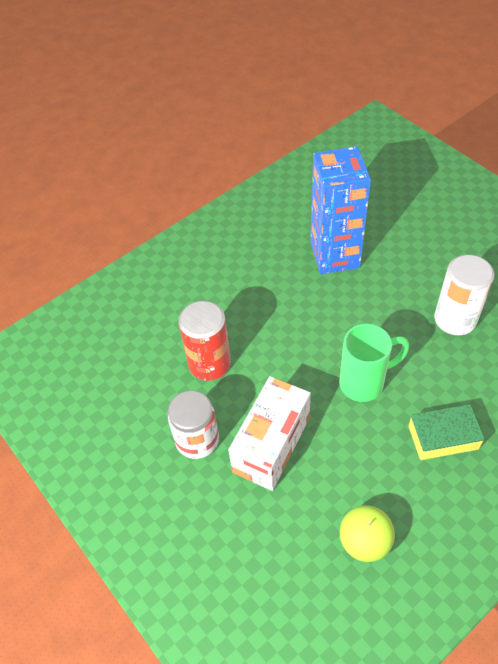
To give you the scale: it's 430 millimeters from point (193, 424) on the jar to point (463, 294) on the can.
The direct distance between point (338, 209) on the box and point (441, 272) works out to 232 millimeters.
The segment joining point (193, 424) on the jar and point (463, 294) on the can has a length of 430 millimeters.
